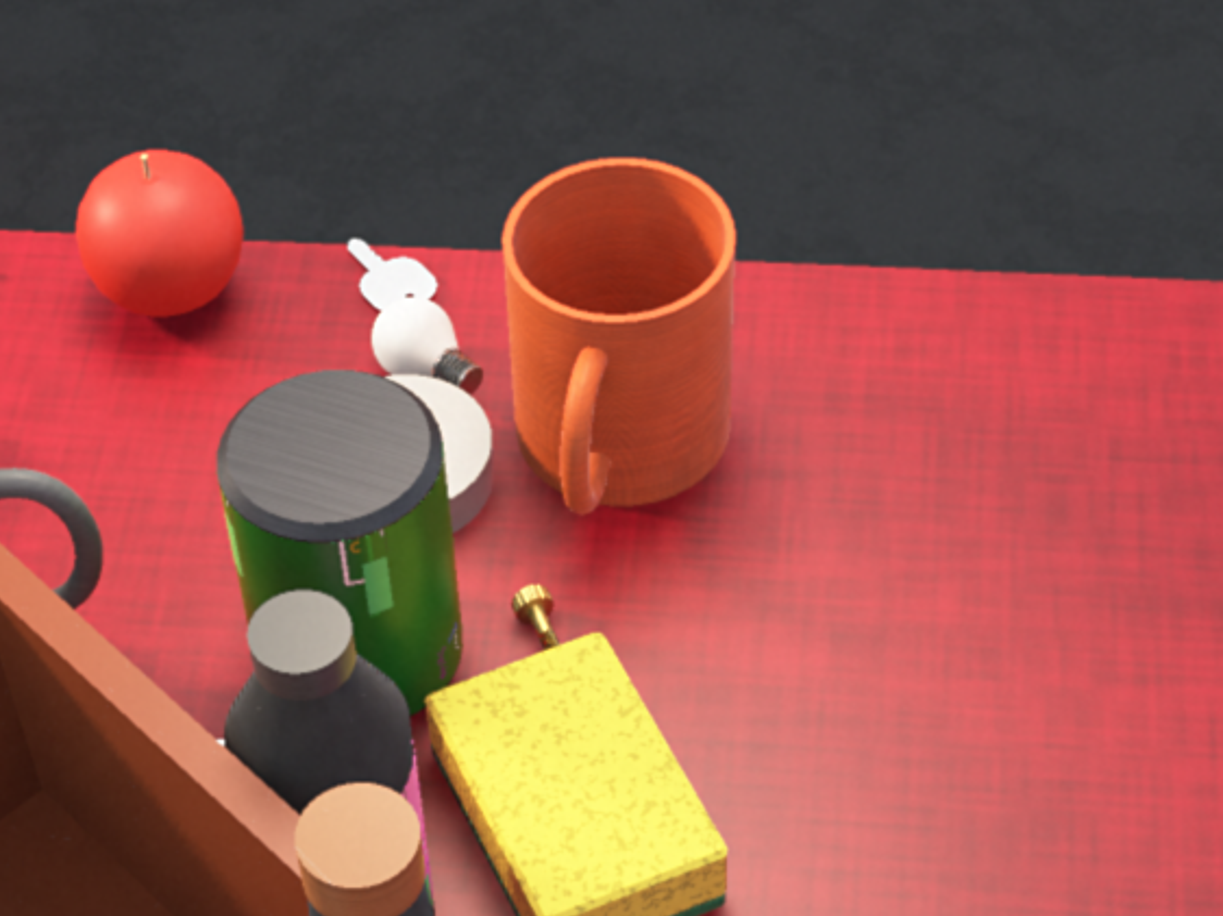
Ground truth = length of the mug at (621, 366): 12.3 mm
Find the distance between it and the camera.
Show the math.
12.3 mm can't be right, so I'll go by the picture.
Real size ≈ 12.3 cm
Opposite edges: (613, 159), (636, 504)
Apparent size = √((636 − 613)² + (504 − 159)²) = 346 px
Focal length ≈ 2780 px
Depth = focal length × real size ÷ apparent size = 2780 × 12.3 ÷ 346 = 98.8 cm
